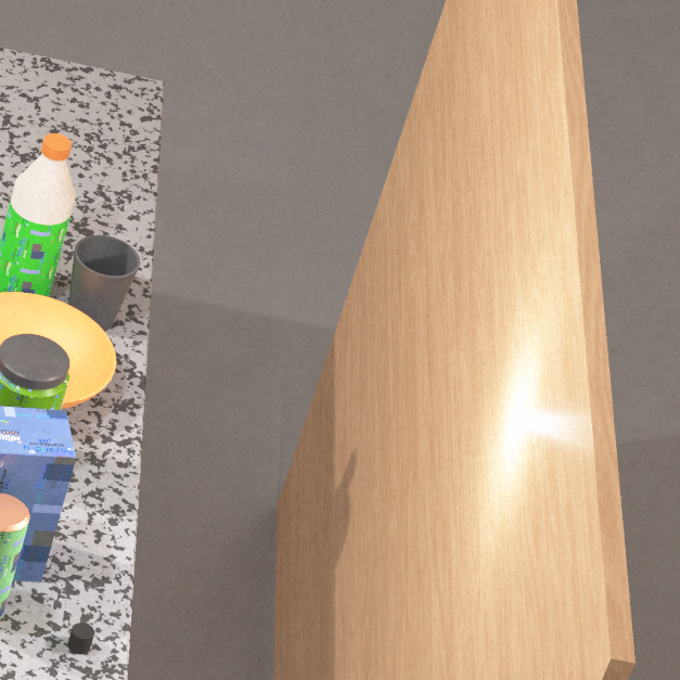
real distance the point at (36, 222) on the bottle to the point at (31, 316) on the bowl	0.11 metres
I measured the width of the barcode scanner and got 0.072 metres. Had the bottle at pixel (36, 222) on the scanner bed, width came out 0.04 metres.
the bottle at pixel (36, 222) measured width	0.04 metres
